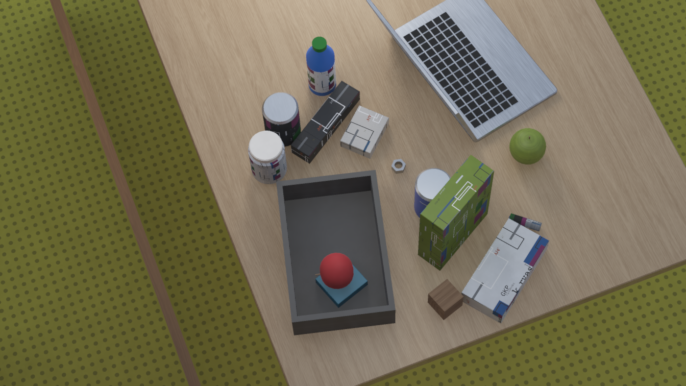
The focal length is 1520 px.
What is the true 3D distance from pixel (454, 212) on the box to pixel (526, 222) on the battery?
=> 25 cm.
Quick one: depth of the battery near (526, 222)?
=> 303 cm.
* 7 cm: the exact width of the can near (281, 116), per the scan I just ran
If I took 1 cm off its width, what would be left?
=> 6 cm.
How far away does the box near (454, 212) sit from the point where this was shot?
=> 277 cm.
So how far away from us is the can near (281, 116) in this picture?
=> 296 cm.
